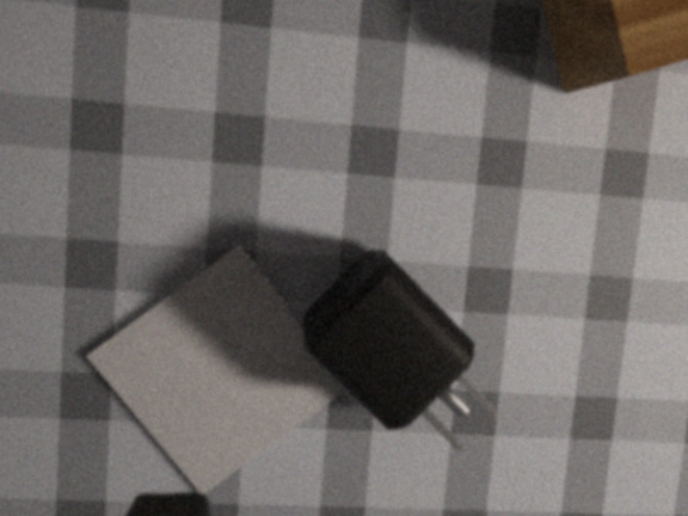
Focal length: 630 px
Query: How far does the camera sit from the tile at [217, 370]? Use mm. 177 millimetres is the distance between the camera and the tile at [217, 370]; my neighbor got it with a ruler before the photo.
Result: 177 millimetres
